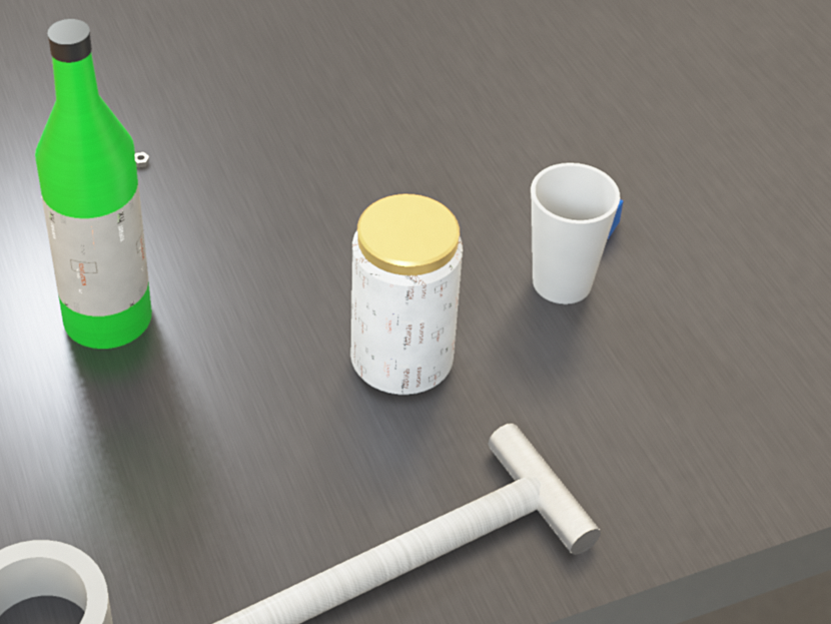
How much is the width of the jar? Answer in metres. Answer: 0.081
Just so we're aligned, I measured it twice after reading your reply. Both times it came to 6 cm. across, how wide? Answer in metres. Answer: 0.06
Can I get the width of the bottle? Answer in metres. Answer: 0.054
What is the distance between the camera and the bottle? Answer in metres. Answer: 0.883
